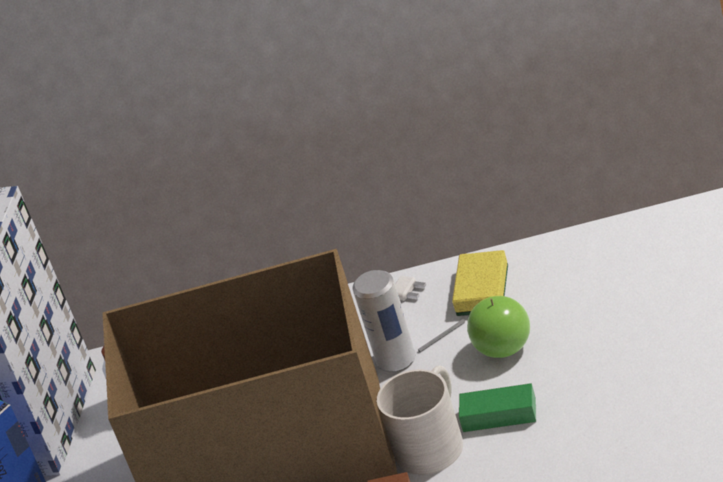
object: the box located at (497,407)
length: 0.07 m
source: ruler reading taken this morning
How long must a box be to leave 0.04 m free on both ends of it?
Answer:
0.15 m
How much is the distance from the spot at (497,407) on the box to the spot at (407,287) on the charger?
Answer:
0.22 m
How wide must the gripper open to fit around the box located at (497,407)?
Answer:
0.04 m
